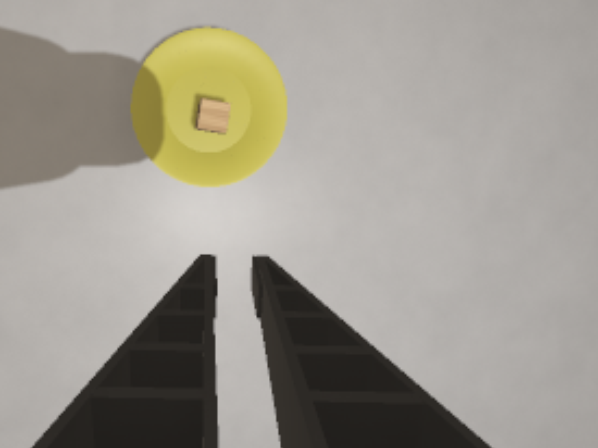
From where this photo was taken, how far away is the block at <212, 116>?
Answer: ~13.8 in
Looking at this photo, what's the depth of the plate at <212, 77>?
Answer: ~14.6 in
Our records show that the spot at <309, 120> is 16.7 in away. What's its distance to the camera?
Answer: 16.7 in
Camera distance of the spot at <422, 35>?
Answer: ~17.6 in
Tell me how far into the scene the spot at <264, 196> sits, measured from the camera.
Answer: ~16.6 in
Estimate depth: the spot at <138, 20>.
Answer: ~13.7 in
